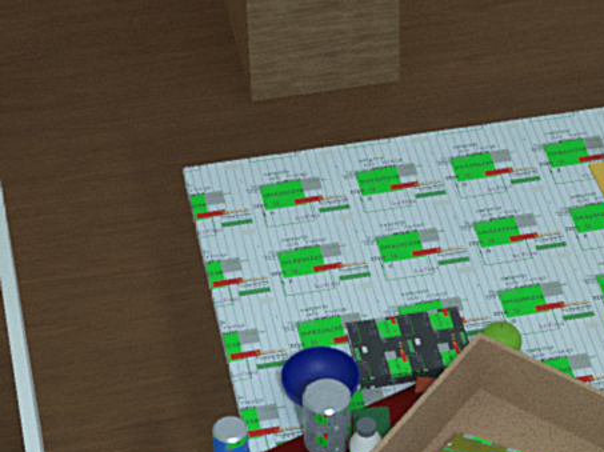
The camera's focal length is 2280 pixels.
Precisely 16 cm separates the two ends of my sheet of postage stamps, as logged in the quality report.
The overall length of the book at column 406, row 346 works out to 19 cm.
